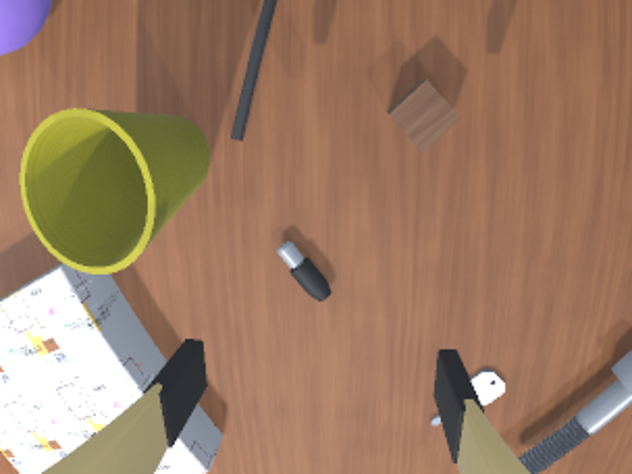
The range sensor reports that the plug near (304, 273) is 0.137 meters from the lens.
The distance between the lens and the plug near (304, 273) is 0.137 meters.
